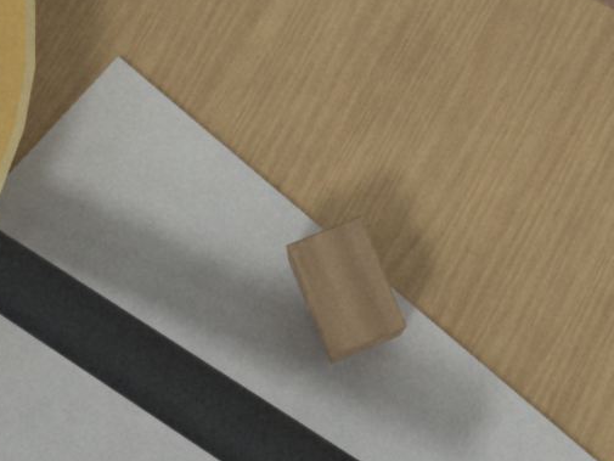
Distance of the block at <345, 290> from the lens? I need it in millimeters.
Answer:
~385 millimeters
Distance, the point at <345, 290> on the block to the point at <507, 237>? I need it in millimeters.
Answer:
~71 millimeters
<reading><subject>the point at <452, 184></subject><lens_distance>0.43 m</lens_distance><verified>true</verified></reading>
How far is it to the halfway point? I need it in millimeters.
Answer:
215 millimeters
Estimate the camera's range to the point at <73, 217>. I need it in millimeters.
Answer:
~427 millimeters
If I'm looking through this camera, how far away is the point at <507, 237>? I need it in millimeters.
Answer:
~426 millimeters
